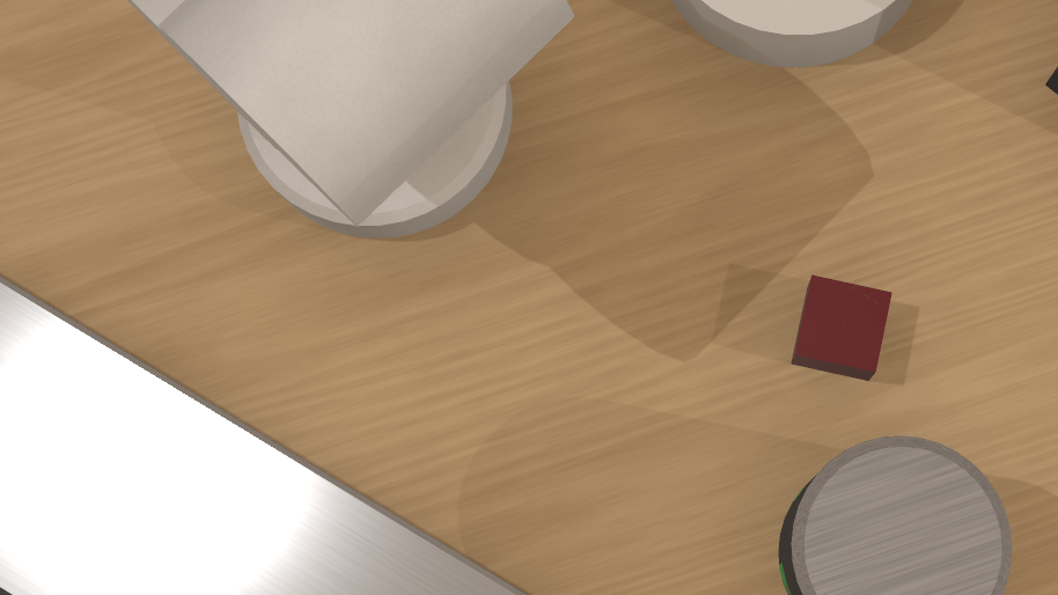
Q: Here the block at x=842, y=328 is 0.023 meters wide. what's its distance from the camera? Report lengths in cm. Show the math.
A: Real size = 2.3 cm (from the question)
Opposite edges: (801, 319), (883, 337)
Apparent size = √((883 − 801)² + (337 − 319)²) = 84 px
Focal length ≈ 2030 px
Distance = focal length × real size / apparent size = 2030 × 2.3 / 84 = 55.6 cm
